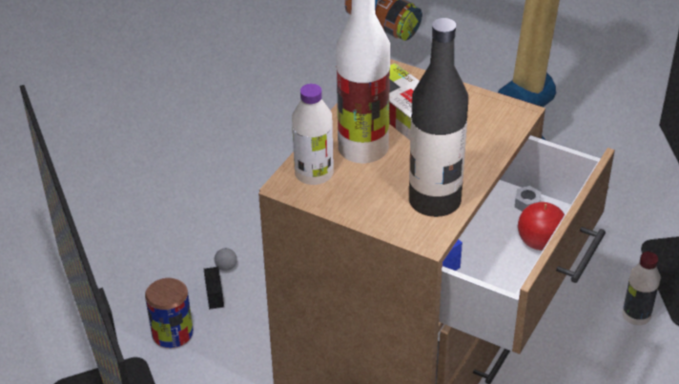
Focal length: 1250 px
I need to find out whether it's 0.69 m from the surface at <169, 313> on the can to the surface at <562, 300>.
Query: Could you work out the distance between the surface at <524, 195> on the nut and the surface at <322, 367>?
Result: 0.42 m
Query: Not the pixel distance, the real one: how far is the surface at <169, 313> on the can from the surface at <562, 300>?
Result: 0.71 m
